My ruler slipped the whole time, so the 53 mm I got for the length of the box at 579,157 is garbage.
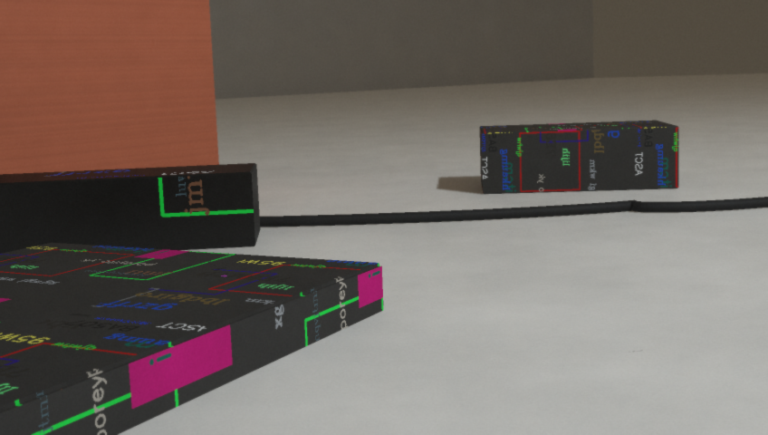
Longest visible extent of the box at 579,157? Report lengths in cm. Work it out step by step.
Distance from the camera ≈ 63.6 cm
Edges: (480, 159), (678, 154)
Size in pixels = √((678 − 480)² + (159 − 154)²) = 198 px
Focal length ≈ 1030 px
Real size = distance from the camera × size in pixels ÷ focal length = 63.6 × 198 ÷ 1030 = 12.2 cm
